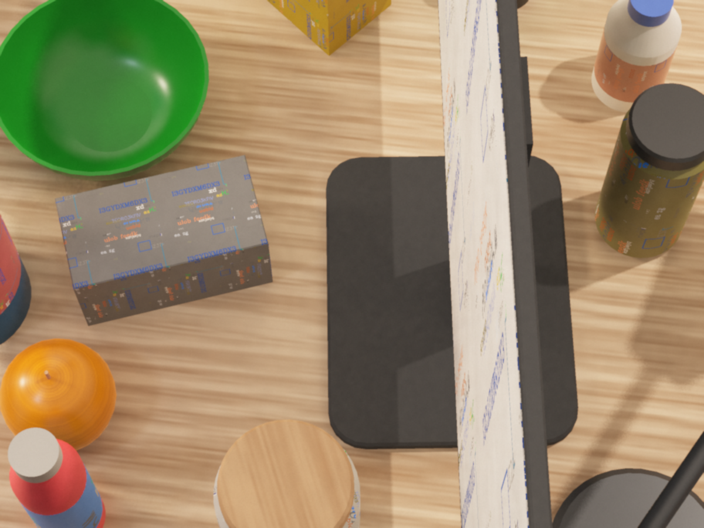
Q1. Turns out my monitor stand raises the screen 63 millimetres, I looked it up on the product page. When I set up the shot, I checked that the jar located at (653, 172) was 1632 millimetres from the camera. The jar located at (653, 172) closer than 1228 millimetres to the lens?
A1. no

